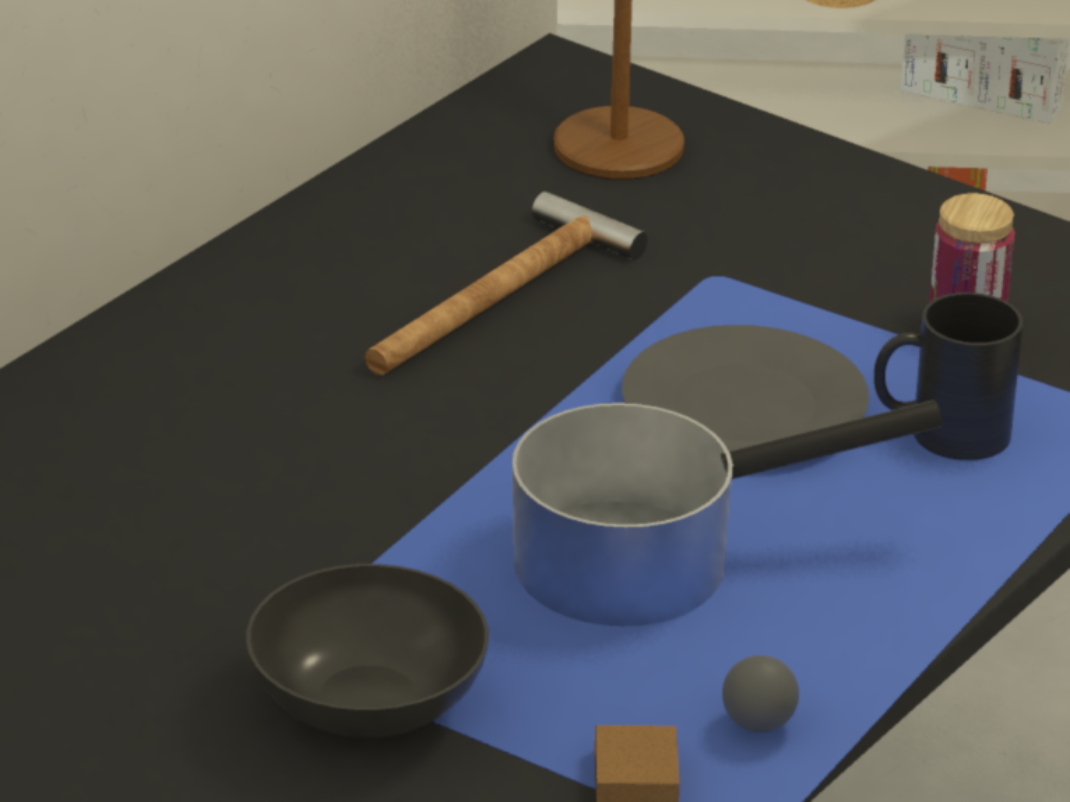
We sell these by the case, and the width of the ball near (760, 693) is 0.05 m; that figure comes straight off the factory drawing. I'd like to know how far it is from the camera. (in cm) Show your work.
Real size ≈ 5.0 cm (given)
Opposite edges: (722, 693), (798, 693)
Size in the image = 798 - 722 = 76 px
Focal length ≈ 3790 px
Depth = focal length · real size / size in the image = 3790 · 5.0 / 76 = 249.3 cm
